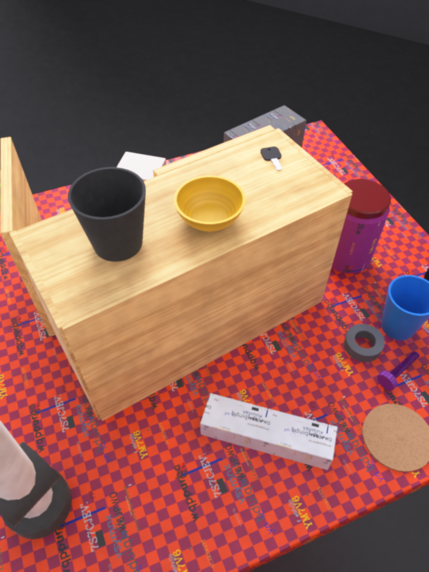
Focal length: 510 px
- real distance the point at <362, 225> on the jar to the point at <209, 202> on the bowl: 27.3 cm
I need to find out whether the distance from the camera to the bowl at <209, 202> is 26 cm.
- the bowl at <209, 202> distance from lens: 63.7 cm
